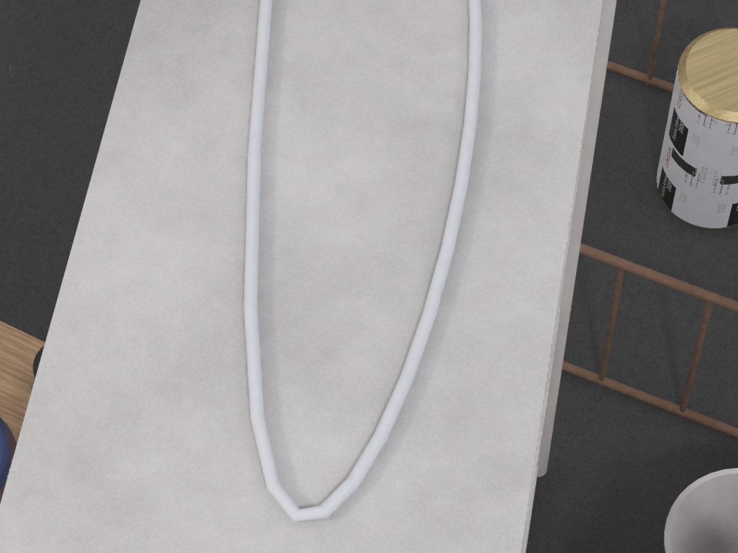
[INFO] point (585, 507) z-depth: 1272 mm
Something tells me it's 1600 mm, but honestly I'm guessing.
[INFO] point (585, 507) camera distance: 1272 mm
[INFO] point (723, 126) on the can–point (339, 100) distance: 567 mm
